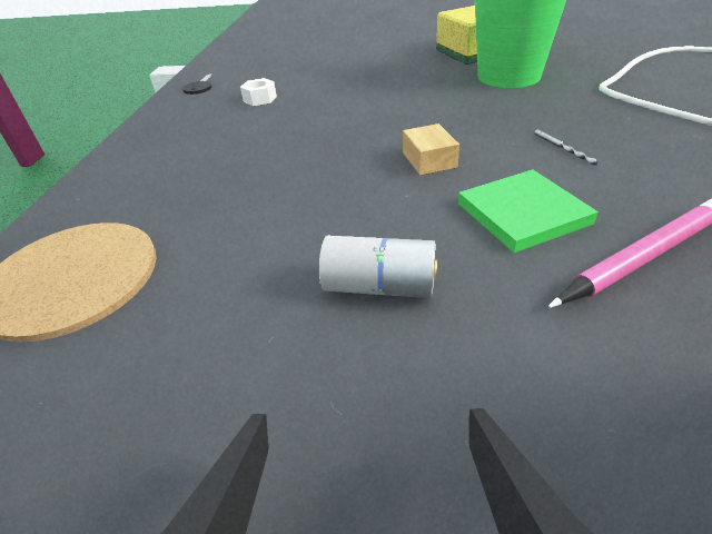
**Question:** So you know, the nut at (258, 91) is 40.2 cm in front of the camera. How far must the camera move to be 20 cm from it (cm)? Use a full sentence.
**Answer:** That comes to 20.2 cm.

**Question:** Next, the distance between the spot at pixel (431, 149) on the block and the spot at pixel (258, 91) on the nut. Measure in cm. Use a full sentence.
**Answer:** As the crow flies, the spot at pixel (431, 149) on the block to the spot at pixel (258, 91) on the nut is 18.9 cm.

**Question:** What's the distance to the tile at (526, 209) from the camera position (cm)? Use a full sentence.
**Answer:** The tile at (526, 209) is at a depth of 25 cm.

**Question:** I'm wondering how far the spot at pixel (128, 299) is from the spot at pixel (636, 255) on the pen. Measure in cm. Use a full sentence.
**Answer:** The direct distance between the spot at pixel (636, 255) on the pen and the spot at pixel (128, 299) works out to 24 cm.

